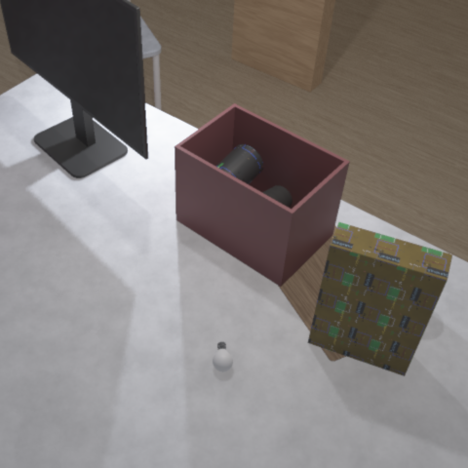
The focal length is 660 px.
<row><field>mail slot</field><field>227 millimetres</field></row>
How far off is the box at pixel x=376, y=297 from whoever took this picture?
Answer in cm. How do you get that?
Actual size ≈ 18.8 cm
Endpoints: (320, 284), (430, 315)
Apparent size = √((430 − 320)² + (315 − 284)²) = 114 px
Depth = focal length × actual size / apparent size = 660 × 18.8 / 114 = 108.8 cm
